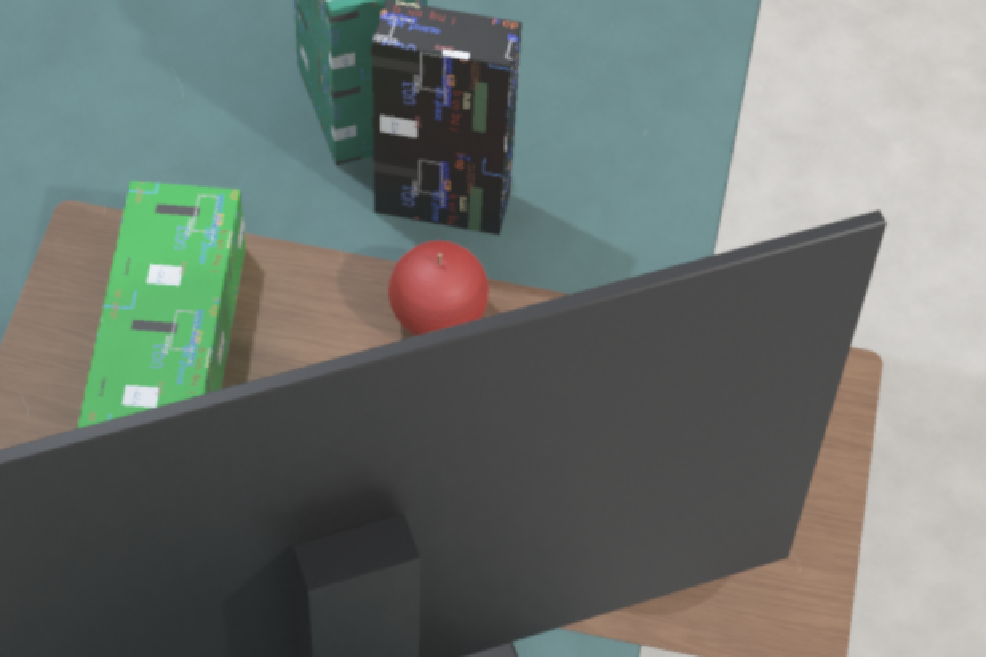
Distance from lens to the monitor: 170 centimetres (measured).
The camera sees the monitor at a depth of 170 centimetres.
